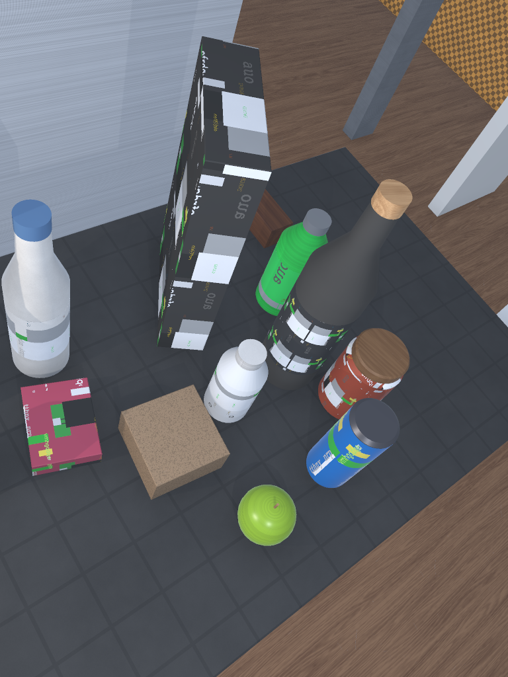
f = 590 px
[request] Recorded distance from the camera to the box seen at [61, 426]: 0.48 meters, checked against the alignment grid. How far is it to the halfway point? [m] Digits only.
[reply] 0.24
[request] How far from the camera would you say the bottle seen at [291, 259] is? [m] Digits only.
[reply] 0.55
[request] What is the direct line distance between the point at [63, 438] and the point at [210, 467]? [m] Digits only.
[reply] 0.12
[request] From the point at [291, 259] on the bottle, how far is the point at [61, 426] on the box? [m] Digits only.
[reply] 0.25
